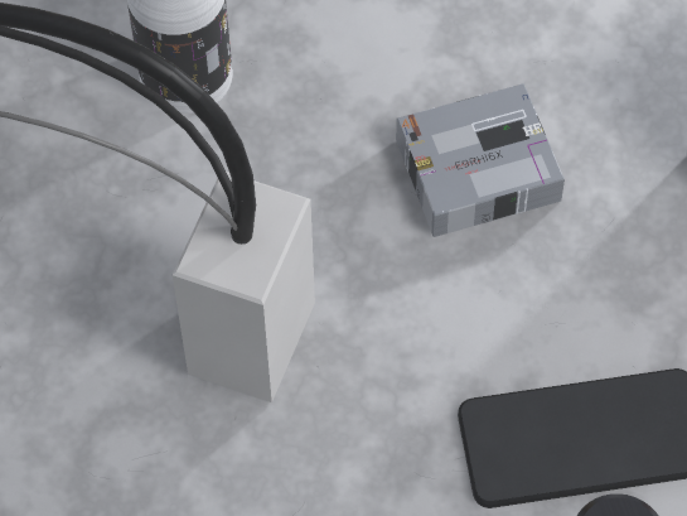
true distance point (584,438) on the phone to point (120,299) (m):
0.31
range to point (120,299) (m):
1.45
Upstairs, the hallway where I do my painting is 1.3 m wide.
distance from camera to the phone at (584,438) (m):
1.4
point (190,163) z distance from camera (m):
1.5
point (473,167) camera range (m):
1.47
